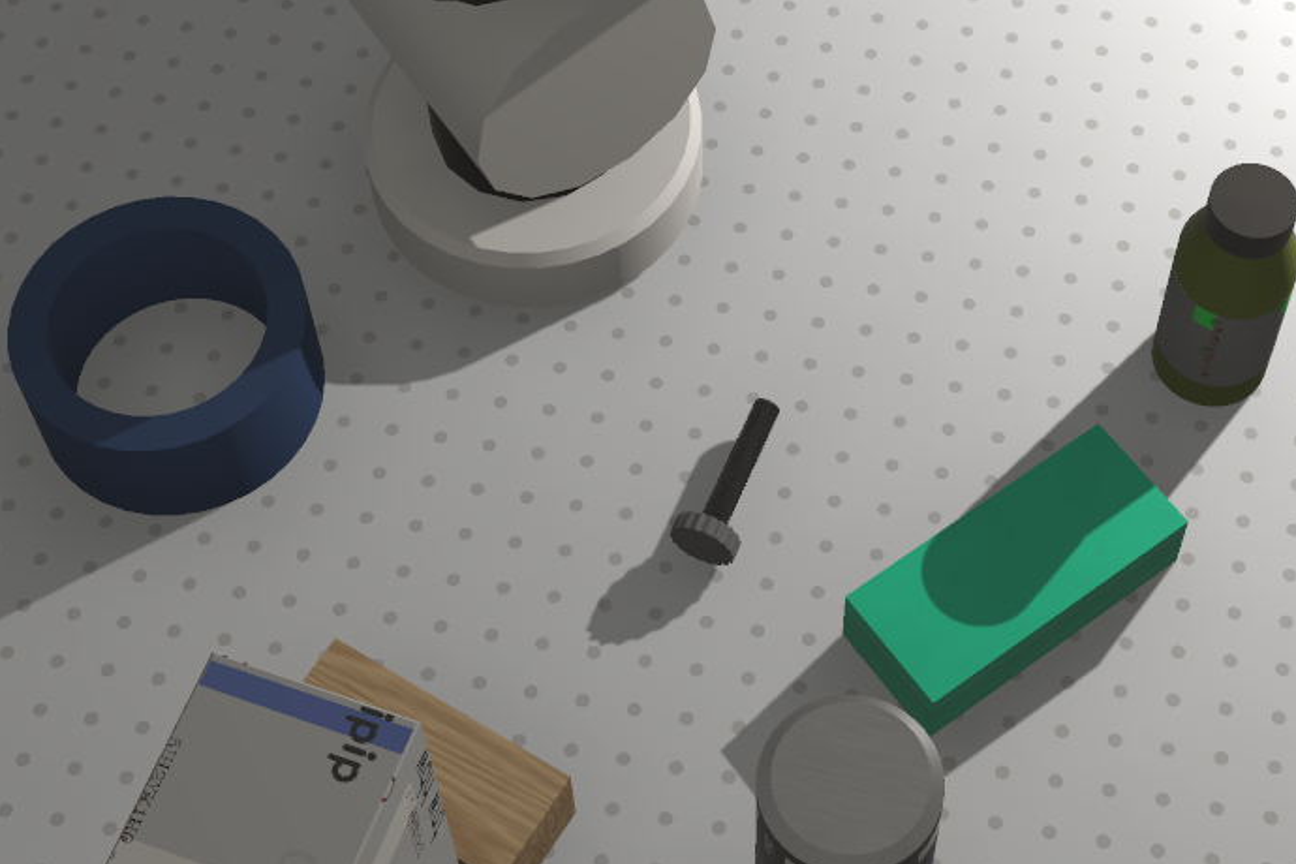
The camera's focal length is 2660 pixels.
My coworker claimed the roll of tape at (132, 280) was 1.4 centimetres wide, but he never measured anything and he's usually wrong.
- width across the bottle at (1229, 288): 4 centimetres.
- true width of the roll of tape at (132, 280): 10 centimetres.
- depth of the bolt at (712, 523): 91 centimetres.
